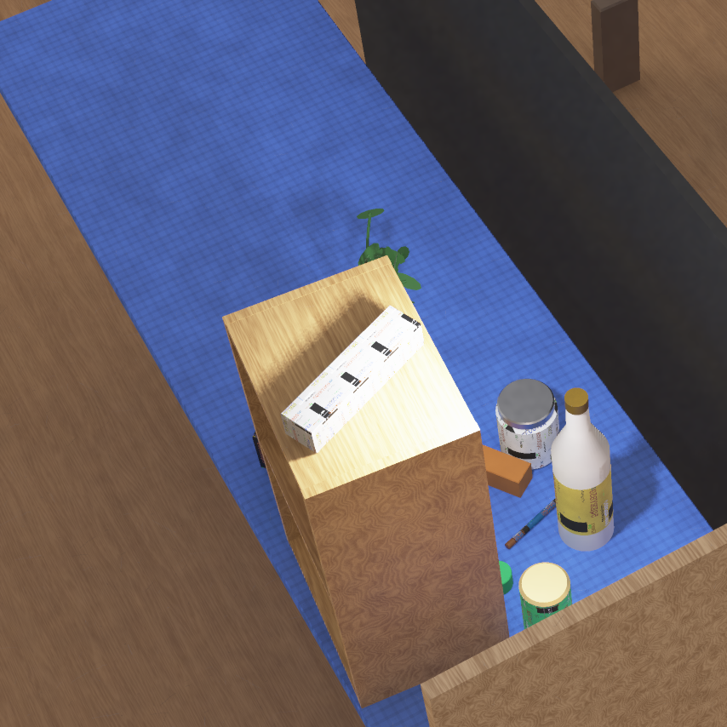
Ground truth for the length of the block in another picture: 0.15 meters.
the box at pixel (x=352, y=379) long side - 0.2 meters
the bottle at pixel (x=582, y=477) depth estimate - 2.65 meters
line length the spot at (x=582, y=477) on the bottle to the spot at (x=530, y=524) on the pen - 0.19 meters
